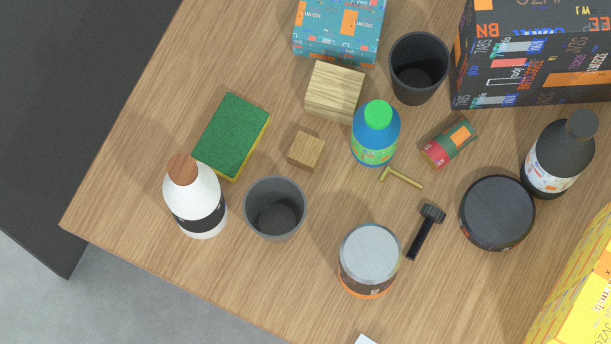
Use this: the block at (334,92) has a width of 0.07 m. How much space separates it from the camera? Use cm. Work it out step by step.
Physical size ~ 7.0 cm (from the question)
Edge pixels: (308, 85), (360, 100)
Size in pixels = sqrt((360 - 308)**2 + (100 - 85)**2) = 54 px
Focal length ~ 1330 px
Depth = focal length * physical size / size in pixels = 1330 * 7.0 / 54 = 172.4 cm
